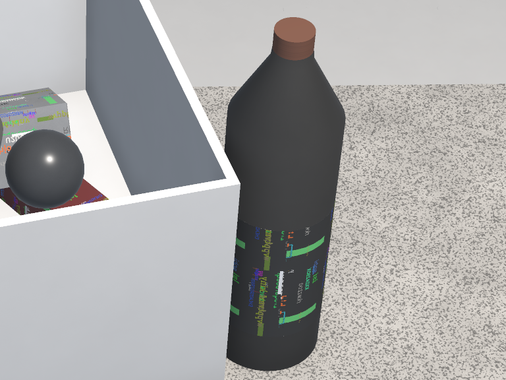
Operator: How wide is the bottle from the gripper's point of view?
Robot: 0.08 m
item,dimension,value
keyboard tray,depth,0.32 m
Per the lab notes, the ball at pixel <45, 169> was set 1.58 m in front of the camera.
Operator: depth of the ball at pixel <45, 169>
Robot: 1.58 m
